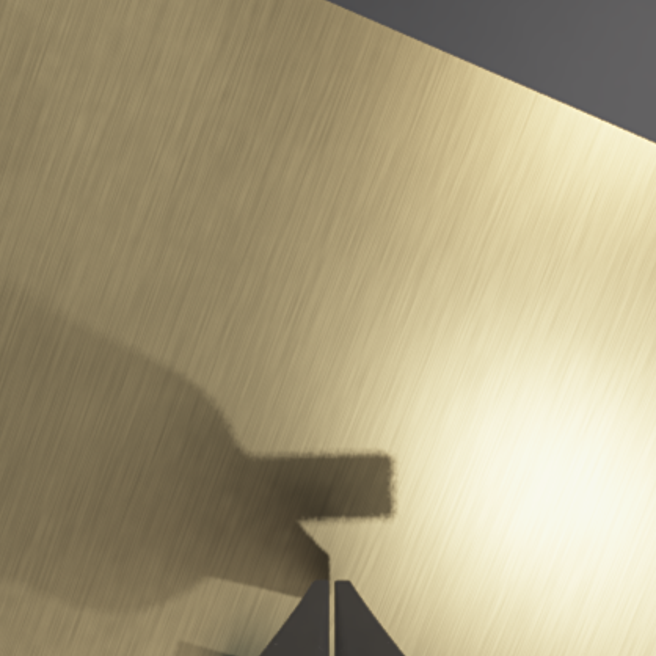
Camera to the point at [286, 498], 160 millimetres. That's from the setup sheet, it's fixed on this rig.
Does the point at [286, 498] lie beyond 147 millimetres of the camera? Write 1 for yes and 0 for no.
1
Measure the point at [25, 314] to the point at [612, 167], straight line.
173 millimetres
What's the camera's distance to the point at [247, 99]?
159 millimetres
